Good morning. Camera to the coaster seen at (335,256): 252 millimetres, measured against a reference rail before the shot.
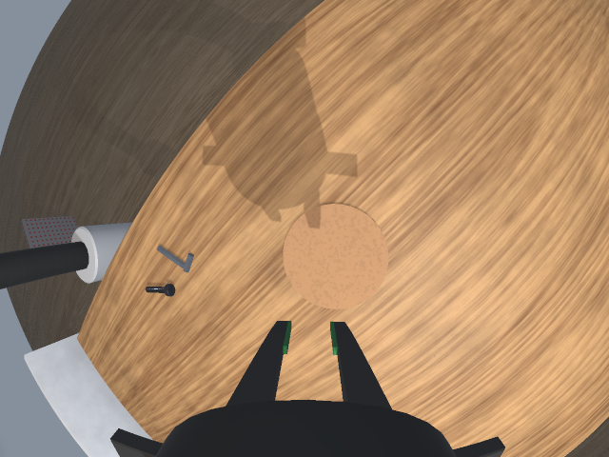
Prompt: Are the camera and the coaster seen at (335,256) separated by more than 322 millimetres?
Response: no

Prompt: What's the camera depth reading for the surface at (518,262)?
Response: 211 millimetres

